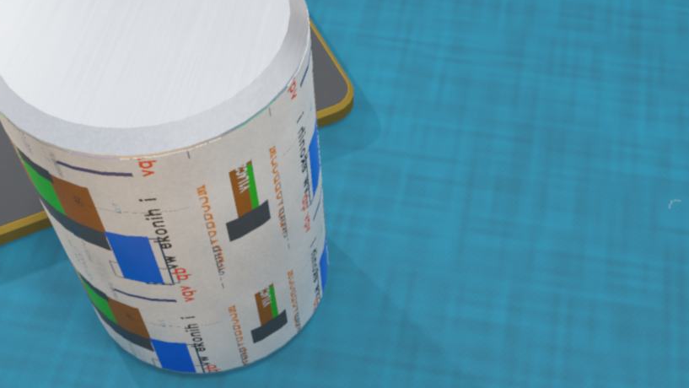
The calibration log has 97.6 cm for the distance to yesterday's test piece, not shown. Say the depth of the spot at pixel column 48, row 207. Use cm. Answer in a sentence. The depth of the spot at pixel column 48, row 207 is 23.1 cm.
